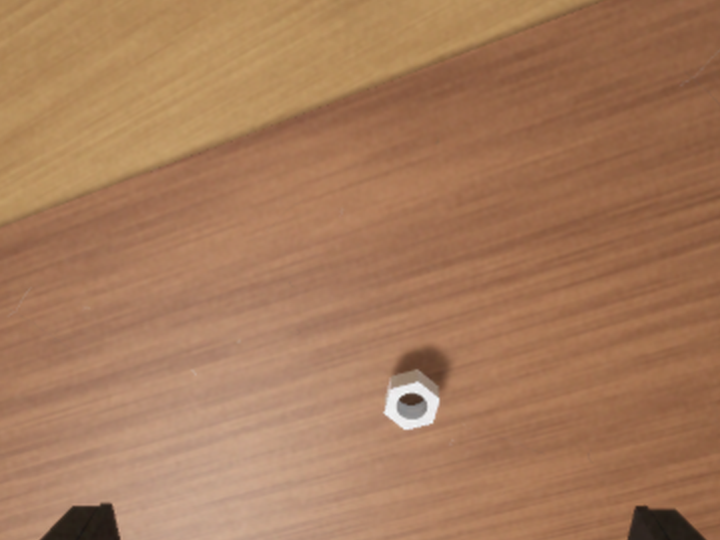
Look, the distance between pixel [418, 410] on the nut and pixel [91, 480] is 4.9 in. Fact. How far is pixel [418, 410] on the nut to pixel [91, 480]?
4.9 in
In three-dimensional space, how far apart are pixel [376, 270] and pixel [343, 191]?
1 in
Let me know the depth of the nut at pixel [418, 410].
7.2 in
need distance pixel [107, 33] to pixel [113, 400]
4.6 in
